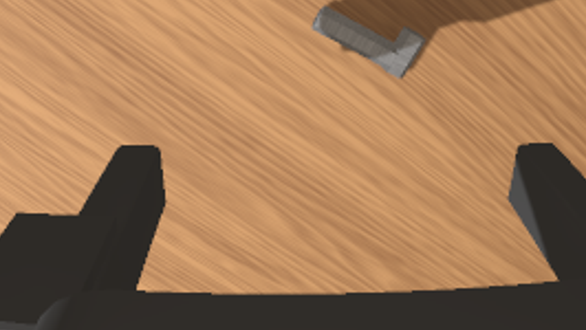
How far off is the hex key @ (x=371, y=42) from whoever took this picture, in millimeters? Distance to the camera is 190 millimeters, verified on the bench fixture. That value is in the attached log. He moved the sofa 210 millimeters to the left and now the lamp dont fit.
190
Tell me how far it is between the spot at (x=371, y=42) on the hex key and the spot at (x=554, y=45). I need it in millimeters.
70
